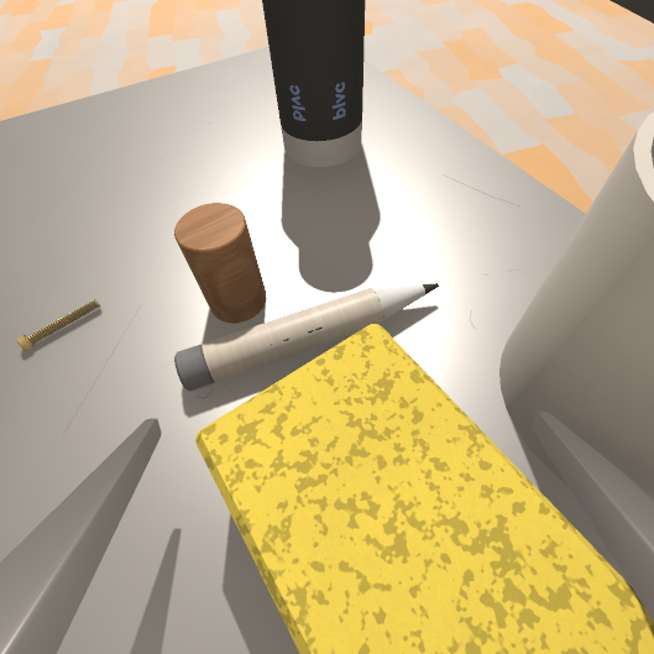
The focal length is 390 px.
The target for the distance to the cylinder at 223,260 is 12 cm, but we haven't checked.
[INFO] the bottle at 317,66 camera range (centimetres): 17
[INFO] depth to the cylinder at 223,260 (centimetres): 13
